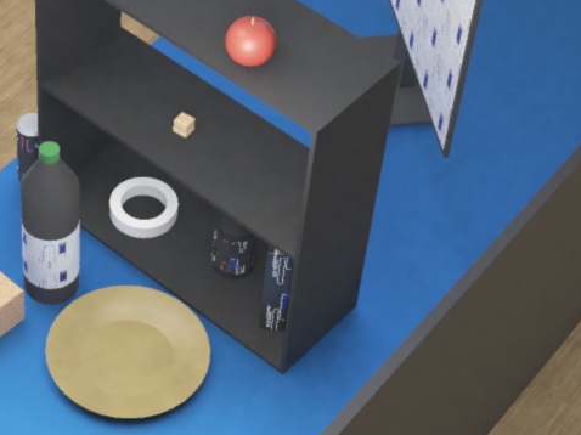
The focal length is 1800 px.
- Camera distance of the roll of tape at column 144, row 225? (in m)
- 2.9 m
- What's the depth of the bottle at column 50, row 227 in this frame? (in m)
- 2.7 m
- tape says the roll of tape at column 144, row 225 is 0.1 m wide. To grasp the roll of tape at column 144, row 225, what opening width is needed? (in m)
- 0.1 m
